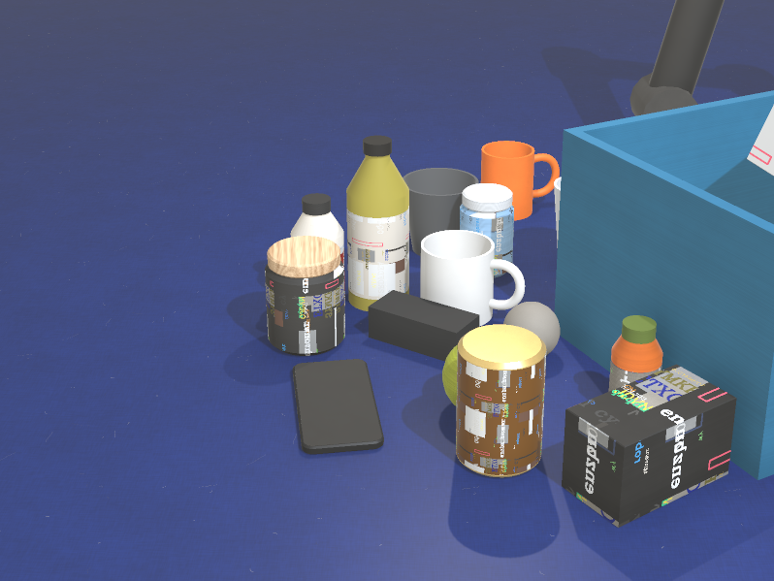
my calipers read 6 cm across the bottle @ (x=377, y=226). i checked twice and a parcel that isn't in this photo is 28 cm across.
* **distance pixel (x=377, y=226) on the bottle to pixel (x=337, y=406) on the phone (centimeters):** 21
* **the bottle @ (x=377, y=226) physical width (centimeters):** 6
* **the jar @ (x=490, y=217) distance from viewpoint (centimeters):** 128
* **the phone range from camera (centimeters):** 106
